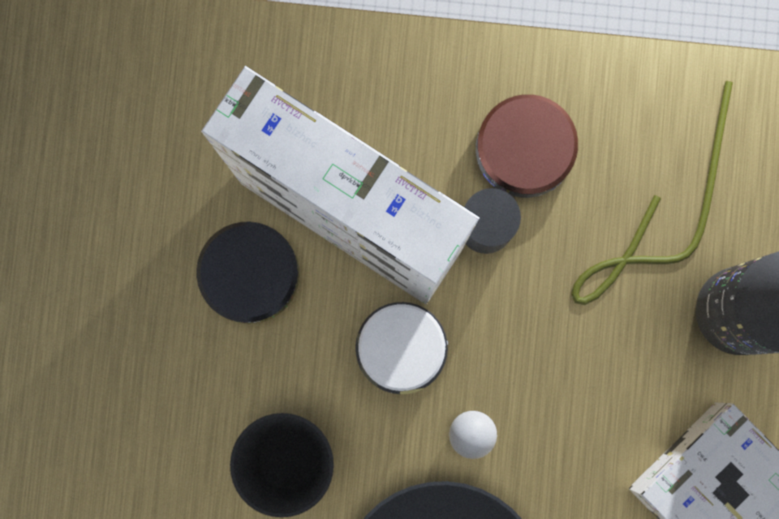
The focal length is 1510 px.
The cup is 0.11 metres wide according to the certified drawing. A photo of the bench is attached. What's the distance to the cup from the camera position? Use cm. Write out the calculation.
Physical span = 11.0 cm (as stated)
Edges: (245, 501), (318, 428)
Span in pixels = √((318 − 245)² + (501 − 428)²) = 103 px
Distance from the camera = focal length × physical span ÷ span in pixels = 1510 × 11.0 ÷ 103 = 161.3 cm
